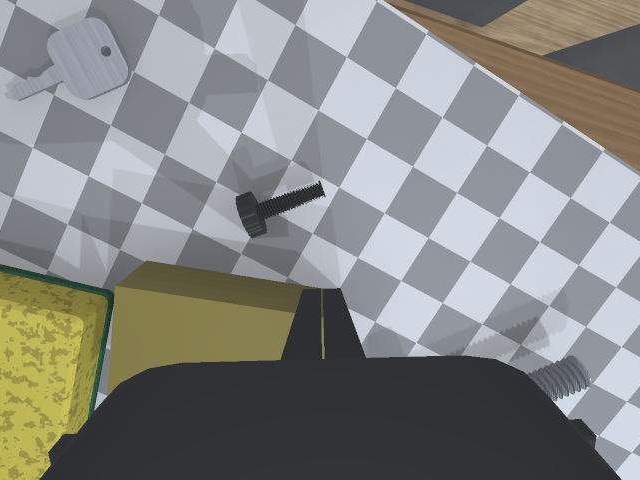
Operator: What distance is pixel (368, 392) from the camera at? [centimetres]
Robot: 6.1
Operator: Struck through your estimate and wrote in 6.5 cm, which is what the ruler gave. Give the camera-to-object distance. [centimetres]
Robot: 6.5
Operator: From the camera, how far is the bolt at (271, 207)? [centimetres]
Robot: 18.5
